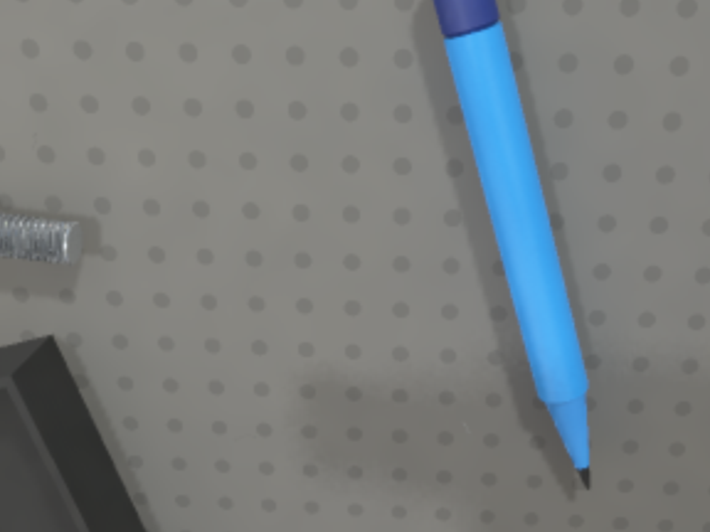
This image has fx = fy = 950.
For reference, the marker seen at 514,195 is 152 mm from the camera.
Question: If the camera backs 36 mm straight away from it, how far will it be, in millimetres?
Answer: 188 mm

